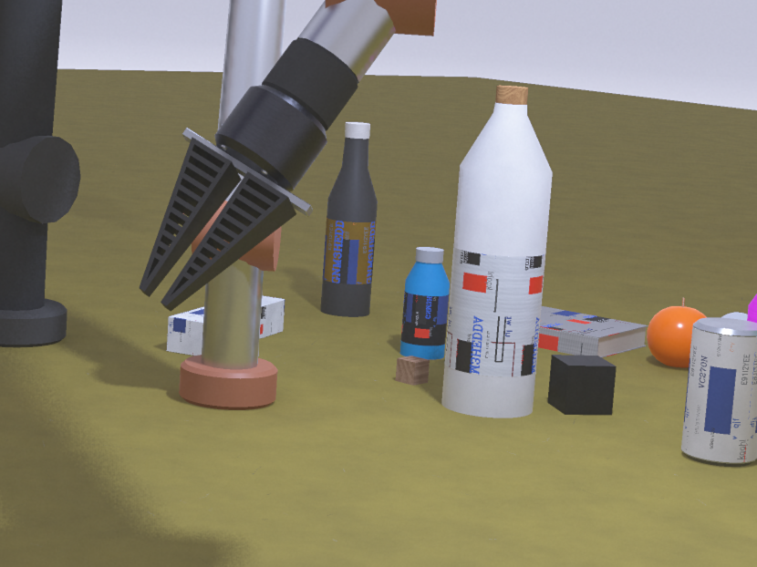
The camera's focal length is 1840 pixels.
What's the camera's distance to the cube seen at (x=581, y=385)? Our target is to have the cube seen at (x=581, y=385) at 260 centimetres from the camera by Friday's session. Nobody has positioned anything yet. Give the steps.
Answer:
Actual size ~ 6.4 cm
Edge pixels: (549, 382), (614, 387)
Size in pixels = sqrt((614 - 549)**2 + (387 - 382)**2) = 65 px
Depth = focal length * actual size / size in pixels = 1840 * 6.4 / 65 = 181.2 cm
